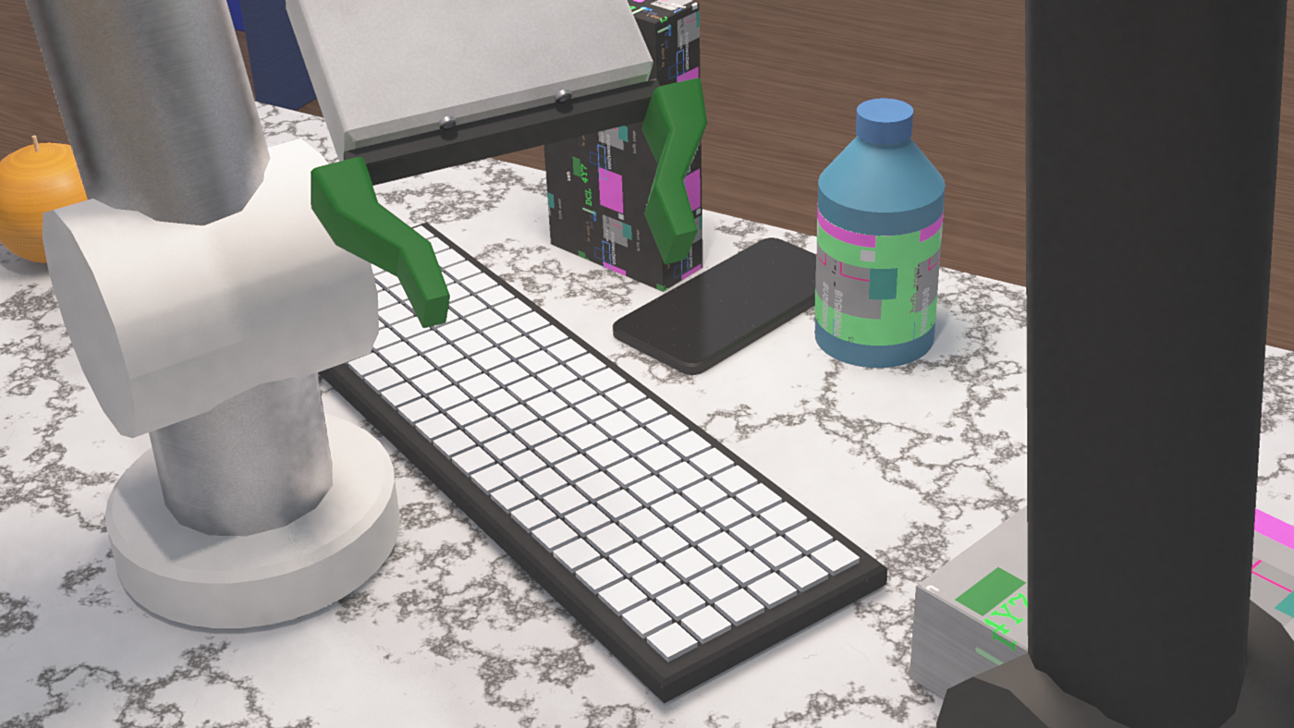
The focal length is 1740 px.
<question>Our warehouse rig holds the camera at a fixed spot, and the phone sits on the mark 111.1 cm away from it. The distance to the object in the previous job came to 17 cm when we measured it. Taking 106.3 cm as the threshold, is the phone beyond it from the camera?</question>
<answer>yes</answer>
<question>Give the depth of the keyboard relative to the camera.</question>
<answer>That's 94.3 cm.</answer>
